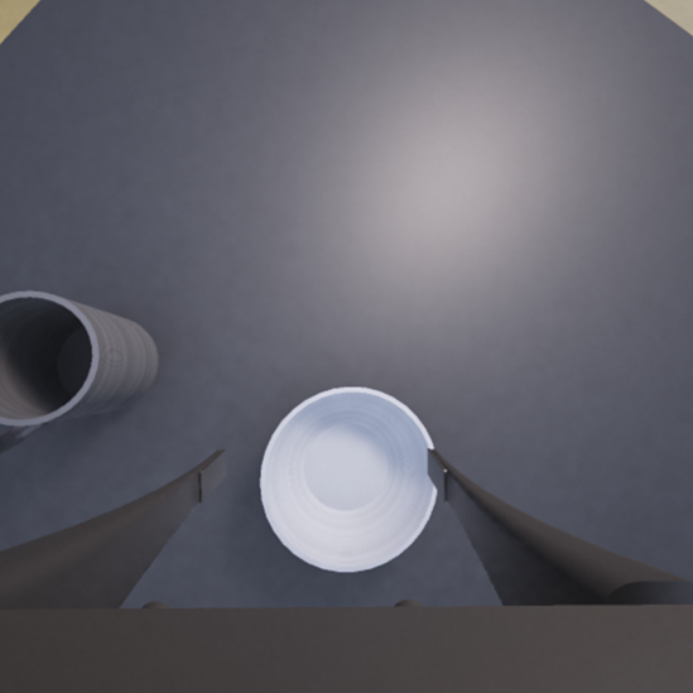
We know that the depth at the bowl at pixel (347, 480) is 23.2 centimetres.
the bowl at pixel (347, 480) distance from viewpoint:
23.2 centimetres
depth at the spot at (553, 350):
26.1 centimetres
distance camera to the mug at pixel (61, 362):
21.7 centimetres
